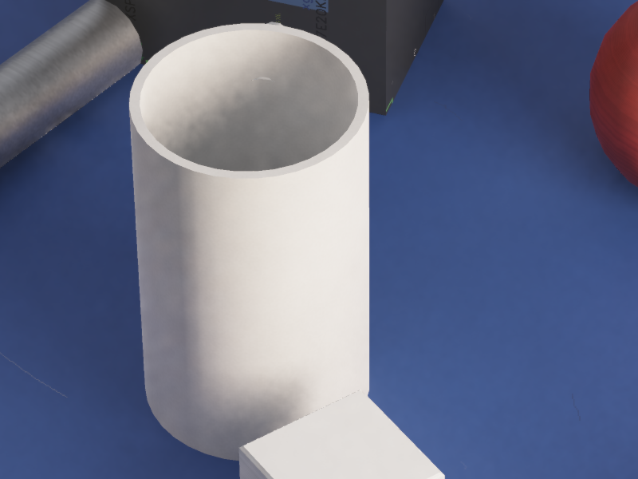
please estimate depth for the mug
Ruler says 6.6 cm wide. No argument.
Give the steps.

Physical size = 6.6 cm, as given
Opposite edges: (137, 247), (368, 234)
Size in the image = √((368 − 137)² + (247 − 234)²) = 231 px
Focal length ≈ 3930 px
Depth = focal length × physical size ÷ size in the image = 3930 × 6.6 ÷ 231 = 112.3 cm
